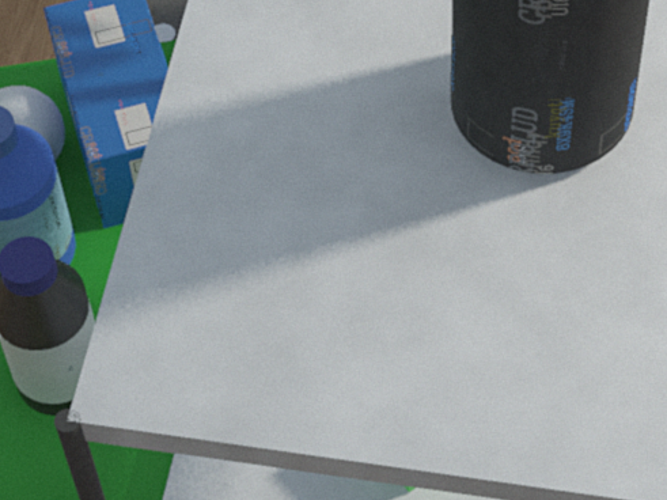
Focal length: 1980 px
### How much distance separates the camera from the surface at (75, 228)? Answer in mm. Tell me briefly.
1226 mm.

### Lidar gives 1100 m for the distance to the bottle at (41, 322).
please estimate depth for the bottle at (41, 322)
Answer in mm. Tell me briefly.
That 1100 m doesn't fit this picture. I'd estimate 1077 mm.

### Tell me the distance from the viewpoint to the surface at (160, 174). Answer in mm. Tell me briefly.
That's 945 mm.

